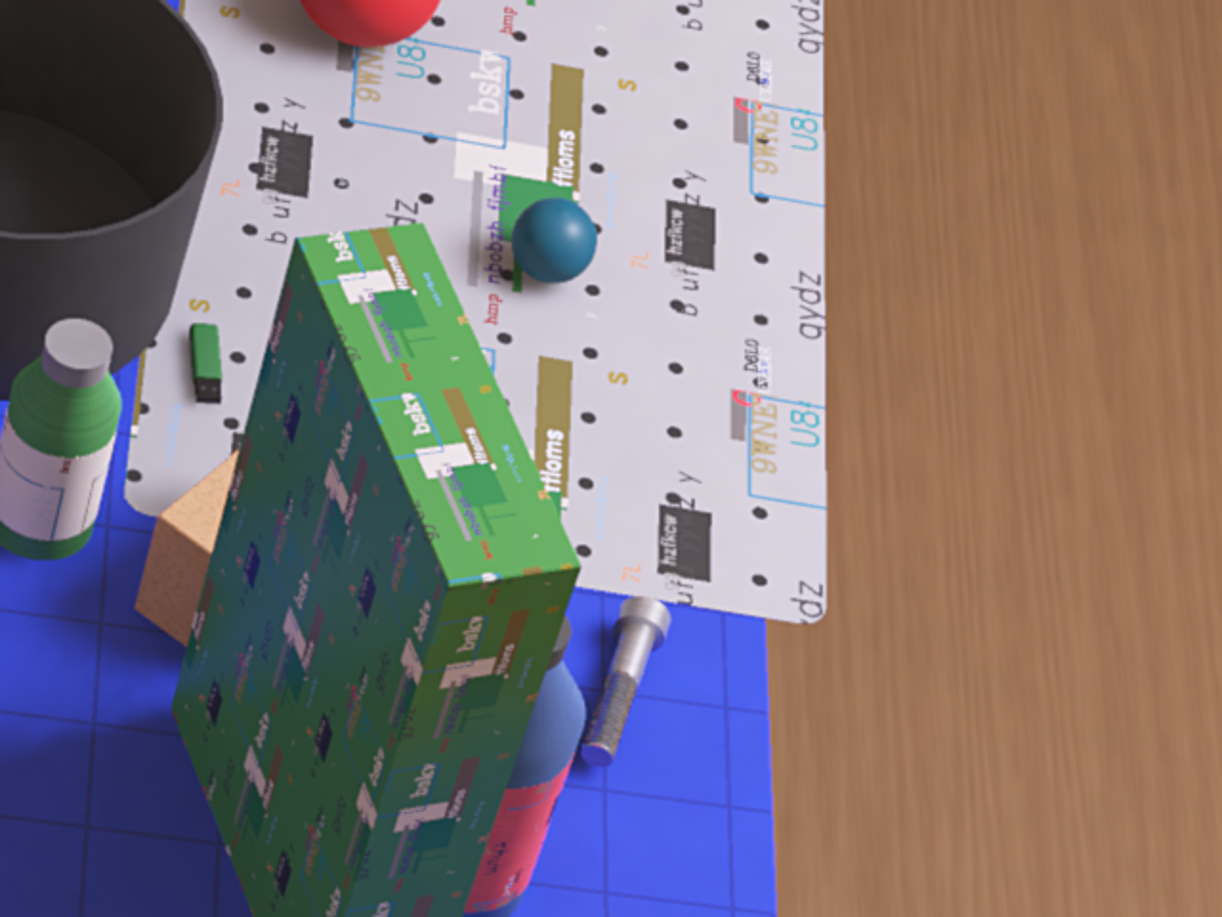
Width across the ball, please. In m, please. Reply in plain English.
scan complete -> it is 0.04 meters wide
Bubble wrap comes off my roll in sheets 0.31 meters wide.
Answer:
0.04 meters wide.
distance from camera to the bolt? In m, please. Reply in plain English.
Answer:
2.4 meters from the camera.
